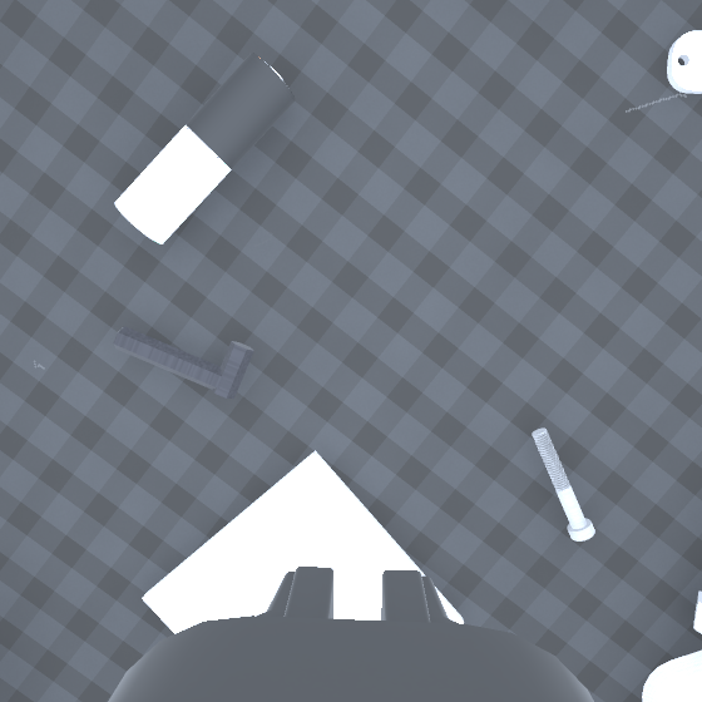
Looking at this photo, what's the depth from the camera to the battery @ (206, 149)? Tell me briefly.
The depth is 207 mm.

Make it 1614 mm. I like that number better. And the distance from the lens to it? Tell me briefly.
Close to 207 mm.

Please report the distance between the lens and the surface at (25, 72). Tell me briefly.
Around 224 mm.

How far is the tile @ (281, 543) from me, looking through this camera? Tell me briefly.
Its depth is about 238 mm.

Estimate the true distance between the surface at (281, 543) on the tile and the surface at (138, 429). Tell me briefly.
Straight line: 70 mm.

